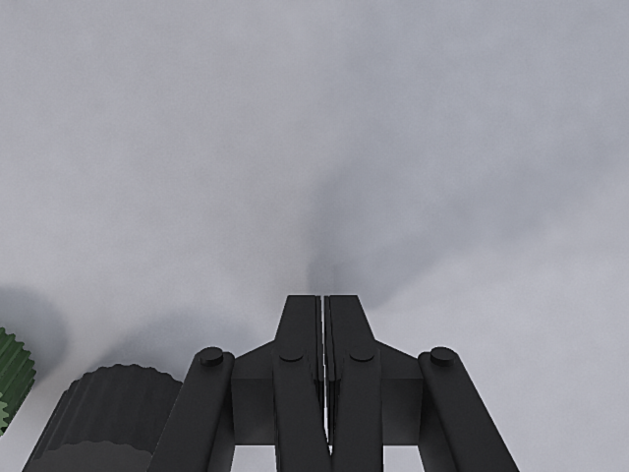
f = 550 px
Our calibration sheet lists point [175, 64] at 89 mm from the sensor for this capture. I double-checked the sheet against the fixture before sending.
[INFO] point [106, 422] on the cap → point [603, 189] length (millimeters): 99
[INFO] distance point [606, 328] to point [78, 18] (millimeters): 115
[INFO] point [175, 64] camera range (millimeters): 89
